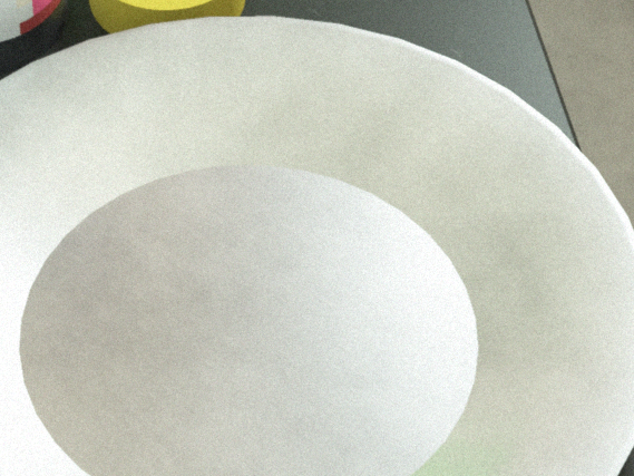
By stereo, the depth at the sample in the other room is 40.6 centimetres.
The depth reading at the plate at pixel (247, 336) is 66.1 centimetres.
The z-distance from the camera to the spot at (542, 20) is 210.5 centimetres.
